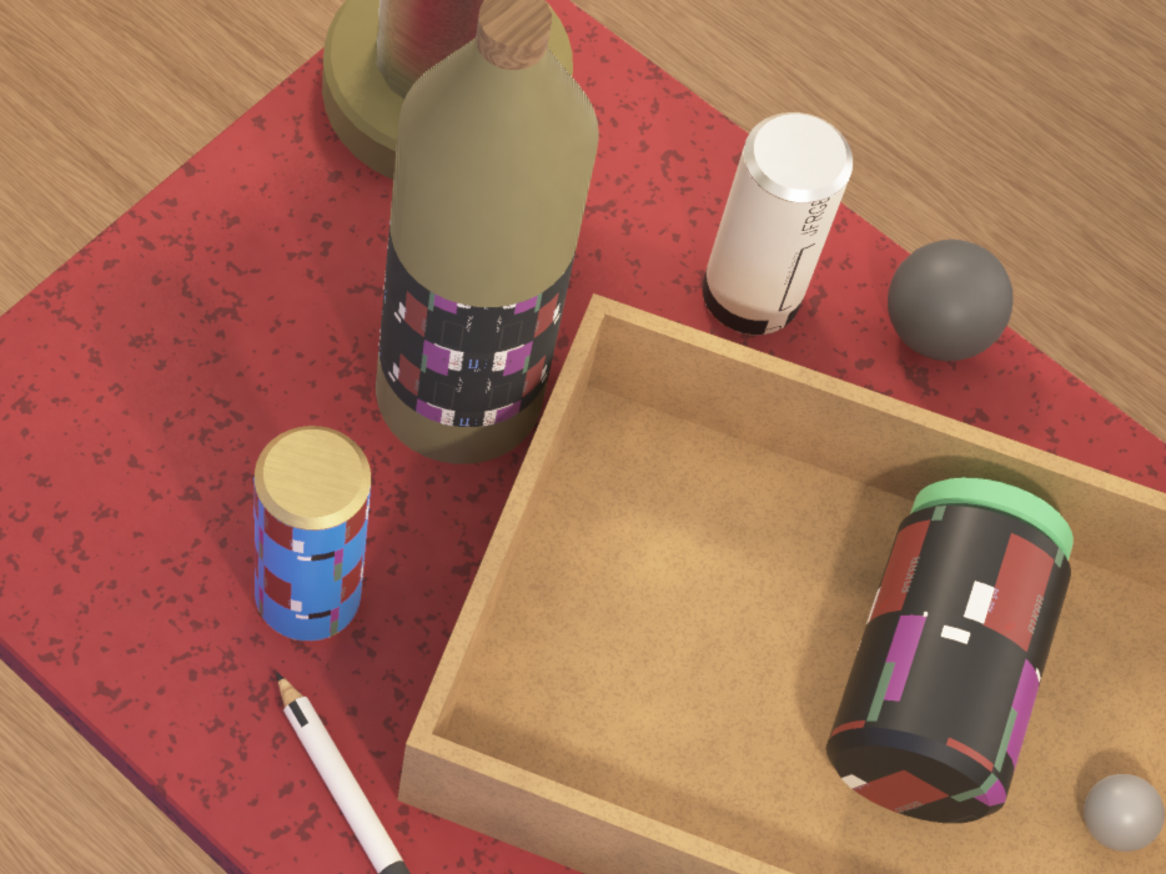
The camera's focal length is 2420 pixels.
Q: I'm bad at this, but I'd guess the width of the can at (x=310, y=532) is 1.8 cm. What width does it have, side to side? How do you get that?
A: Depth ≈ 111.0 cm
Opposite edges: (255, 533), (366, 533)
Apparent size = 366 − 255 = 111 px
True size = depth × apparent size ÷ focal length = 111.0 × 111 ÷ 2420 = 5.1 cm
